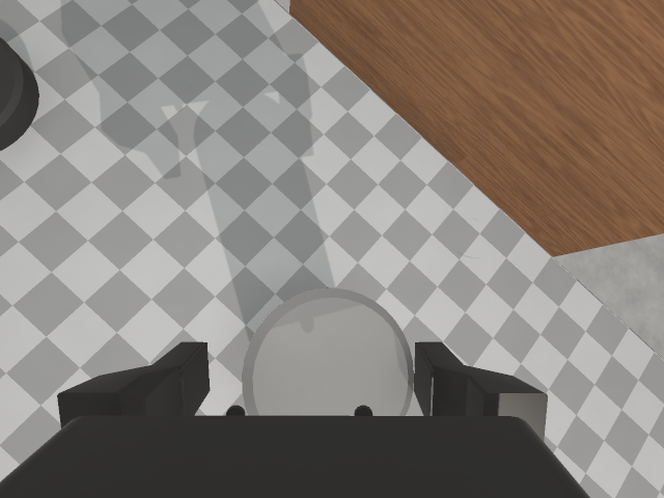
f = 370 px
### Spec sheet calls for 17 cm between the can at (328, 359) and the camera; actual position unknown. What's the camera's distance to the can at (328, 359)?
Around 13.6 cm.

